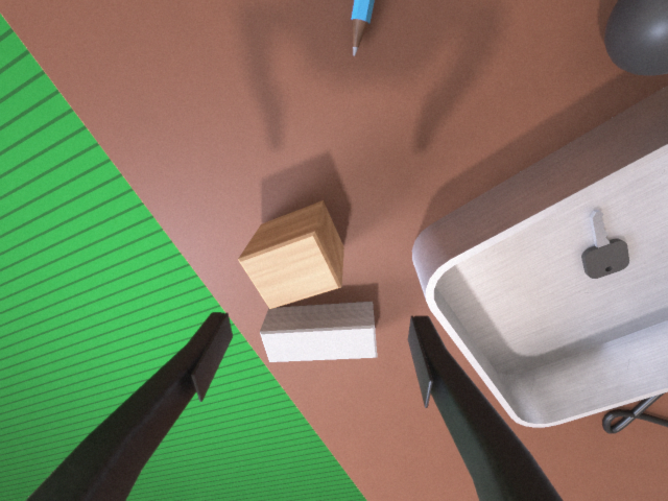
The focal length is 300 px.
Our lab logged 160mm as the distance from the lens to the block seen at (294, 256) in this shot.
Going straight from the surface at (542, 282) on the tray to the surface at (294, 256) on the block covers 178mm.
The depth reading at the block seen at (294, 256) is 160mm.
